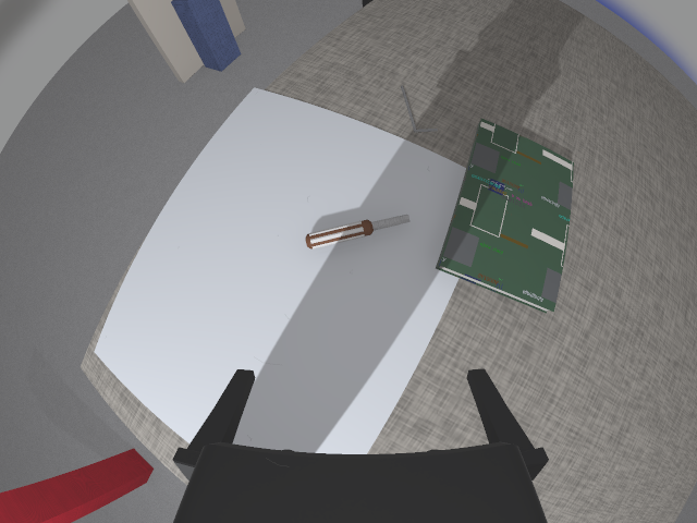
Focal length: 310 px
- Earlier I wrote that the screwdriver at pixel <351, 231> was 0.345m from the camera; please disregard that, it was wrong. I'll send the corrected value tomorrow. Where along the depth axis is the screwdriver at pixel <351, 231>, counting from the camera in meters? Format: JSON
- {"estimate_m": 0.294}
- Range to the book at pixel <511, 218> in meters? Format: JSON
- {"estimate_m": 0.289}
